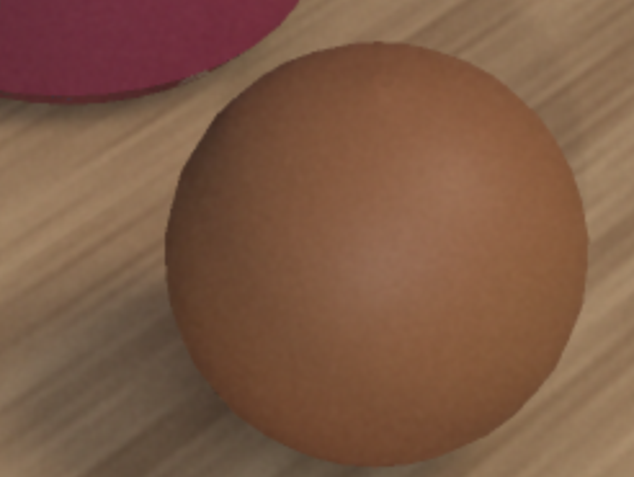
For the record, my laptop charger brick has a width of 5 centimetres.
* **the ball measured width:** 5.2 centimetres
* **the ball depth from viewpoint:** 29.6 centimetres
